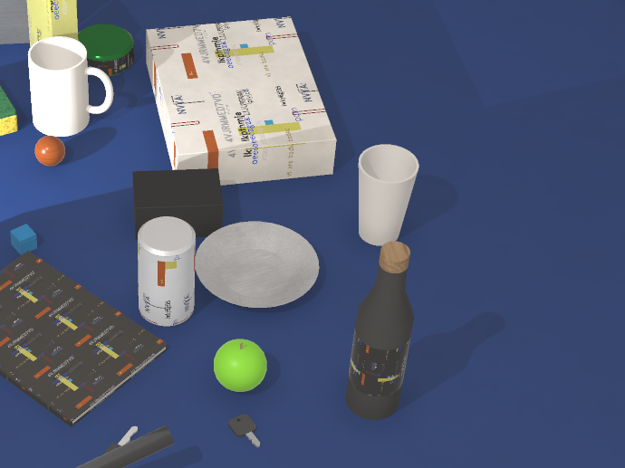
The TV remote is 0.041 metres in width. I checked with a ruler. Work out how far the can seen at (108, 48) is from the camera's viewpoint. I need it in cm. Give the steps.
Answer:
Actual span: about 7.1 cm
Edge pixels: (86, 56), (133, 39)
Span in pixels = sqrt((133 - 86)^2 + (56 - 39)^2) = 50 px
Focal length: about 1500 px
Distance from the camera = focal length * actual span / span in pixels = 1500 * 7.1 / 50 = 213.0 cm
